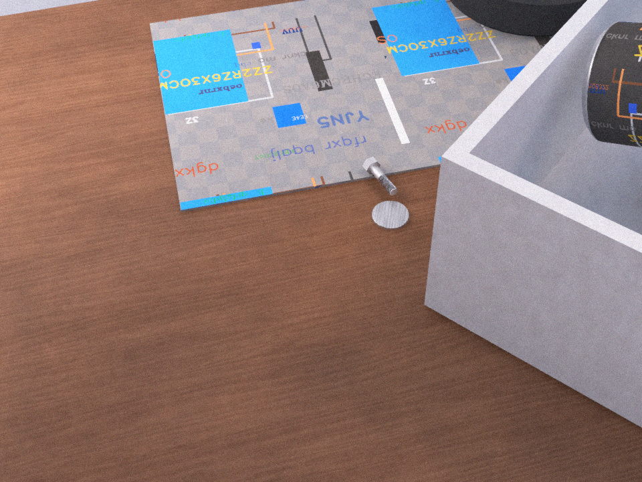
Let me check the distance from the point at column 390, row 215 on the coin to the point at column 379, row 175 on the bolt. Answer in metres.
0.03
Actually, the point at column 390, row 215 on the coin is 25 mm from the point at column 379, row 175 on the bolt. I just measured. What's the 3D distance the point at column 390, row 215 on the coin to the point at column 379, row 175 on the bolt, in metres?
0.025
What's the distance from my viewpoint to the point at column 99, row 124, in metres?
0.522
